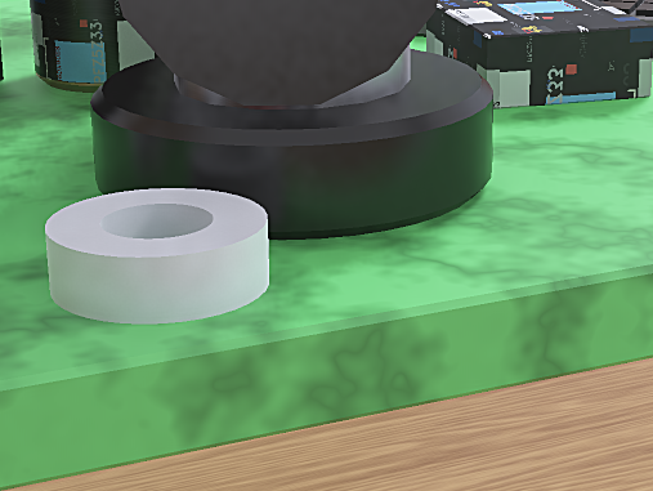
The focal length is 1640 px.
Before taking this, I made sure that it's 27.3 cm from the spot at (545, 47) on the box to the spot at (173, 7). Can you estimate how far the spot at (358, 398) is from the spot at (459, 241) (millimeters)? 99 millimetres
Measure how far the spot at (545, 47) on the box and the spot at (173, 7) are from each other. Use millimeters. 273 millimetres
